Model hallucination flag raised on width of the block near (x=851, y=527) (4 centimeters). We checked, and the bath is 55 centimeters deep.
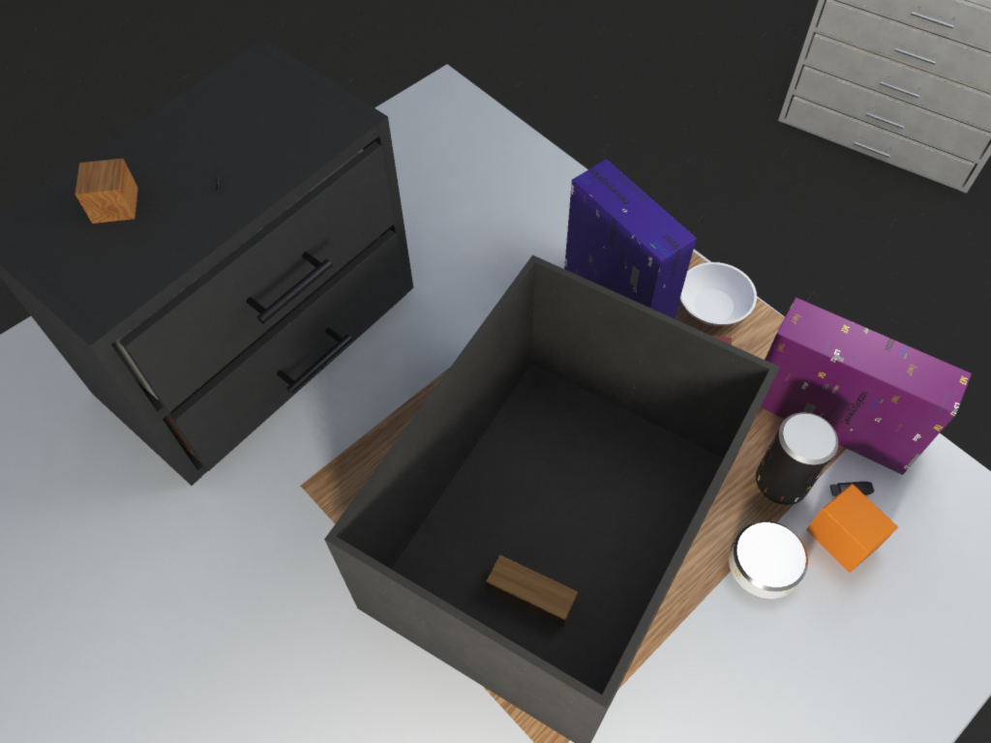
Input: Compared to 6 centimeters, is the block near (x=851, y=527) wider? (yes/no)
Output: Yes.
